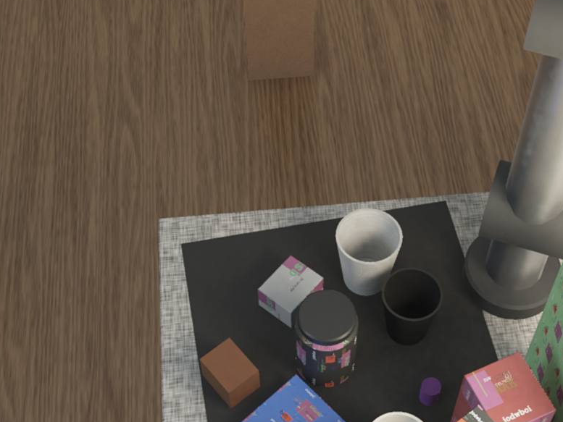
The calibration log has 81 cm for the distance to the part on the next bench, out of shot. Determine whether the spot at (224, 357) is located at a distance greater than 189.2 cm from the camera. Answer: no
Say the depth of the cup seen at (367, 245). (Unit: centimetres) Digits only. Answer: 137.5
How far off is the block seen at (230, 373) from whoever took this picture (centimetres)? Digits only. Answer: 125.8
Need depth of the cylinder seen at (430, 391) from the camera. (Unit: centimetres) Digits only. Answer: 125.2
